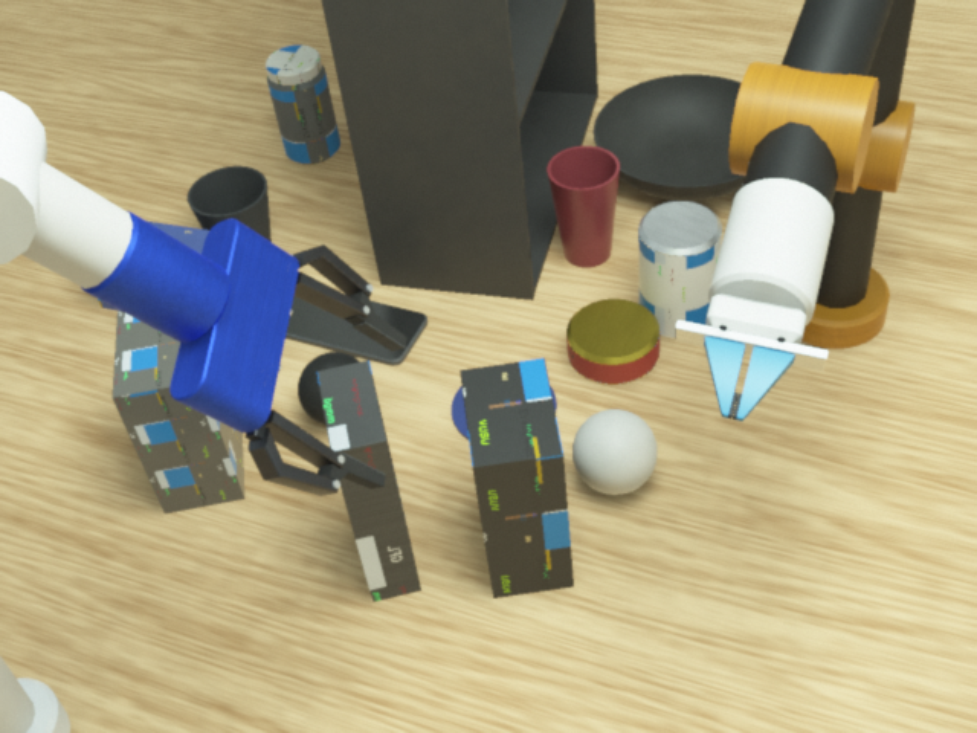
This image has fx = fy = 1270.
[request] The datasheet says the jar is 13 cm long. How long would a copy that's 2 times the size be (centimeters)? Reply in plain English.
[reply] It works out to 26 centimetres.
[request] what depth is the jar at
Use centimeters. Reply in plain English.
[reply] The range from the camera to the jar is 136.5 centimetres.
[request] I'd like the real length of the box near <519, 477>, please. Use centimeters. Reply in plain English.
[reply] The longest visible dimension of the box near <519, 477> is 18.7 centimetres.
